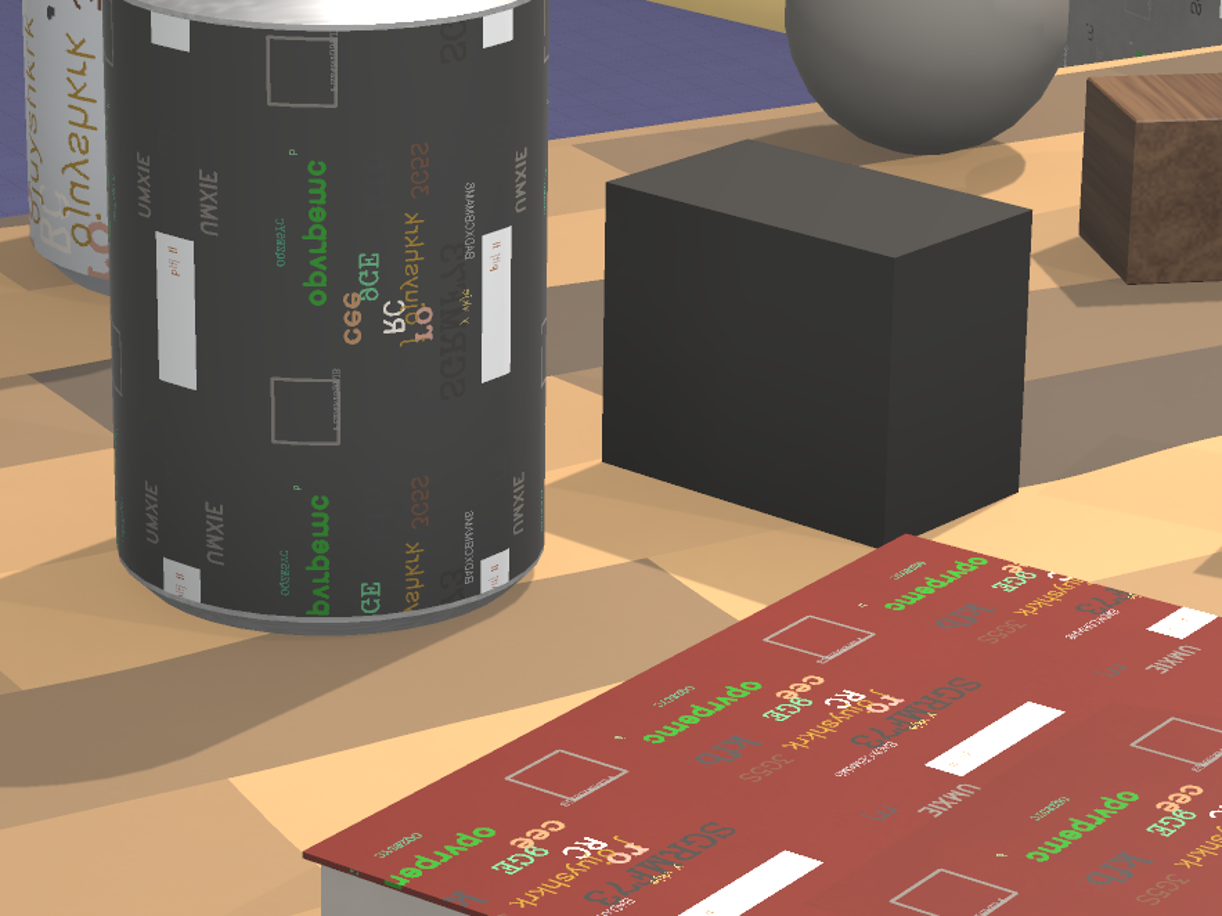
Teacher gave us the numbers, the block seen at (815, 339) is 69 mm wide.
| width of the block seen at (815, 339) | 69 mm |
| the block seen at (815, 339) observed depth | 659 mm |
